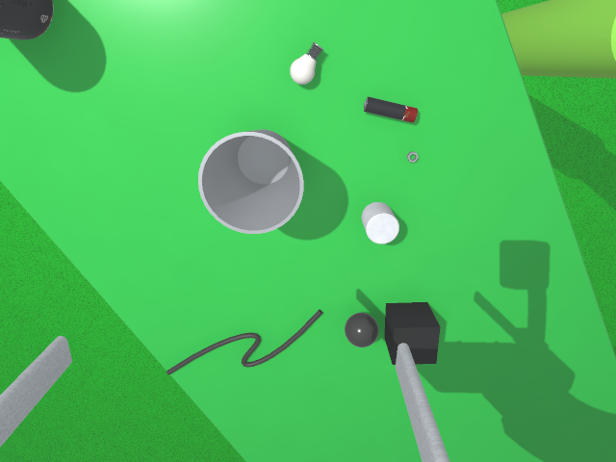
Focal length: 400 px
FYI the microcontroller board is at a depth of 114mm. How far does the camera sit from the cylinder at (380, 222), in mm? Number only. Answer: 399
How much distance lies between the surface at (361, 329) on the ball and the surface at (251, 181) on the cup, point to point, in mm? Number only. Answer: 204
